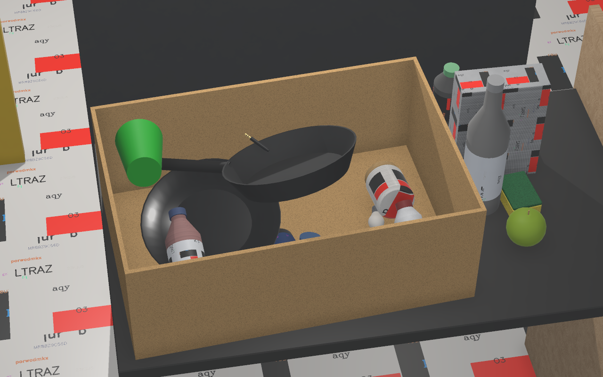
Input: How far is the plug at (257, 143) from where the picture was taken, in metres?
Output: 2.55 m.
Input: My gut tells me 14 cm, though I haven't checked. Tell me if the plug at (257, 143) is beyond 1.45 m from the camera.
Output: Yes.
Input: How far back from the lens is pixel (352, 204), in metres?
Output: 2.66 m.
